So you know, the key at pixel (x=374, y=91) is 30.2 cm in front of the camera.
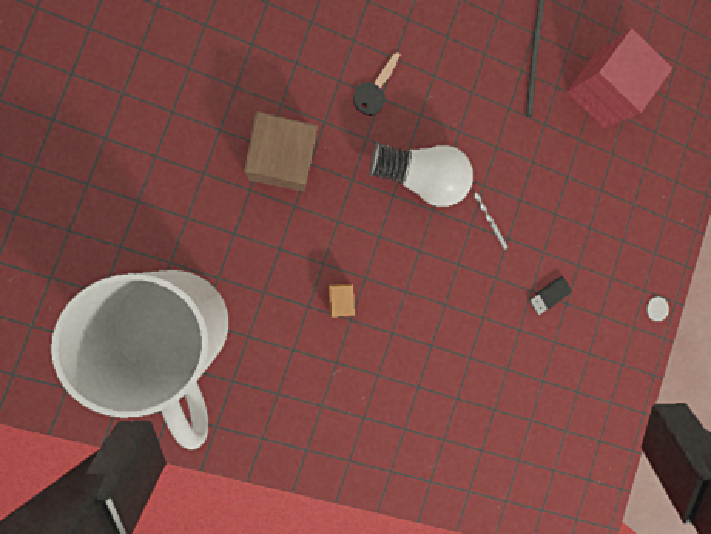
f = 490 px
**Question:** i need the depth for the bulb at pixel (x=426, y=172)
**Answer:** 27.8 cm.

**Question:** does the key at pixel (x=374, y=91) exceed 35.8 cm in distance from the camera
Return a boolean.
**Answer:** False

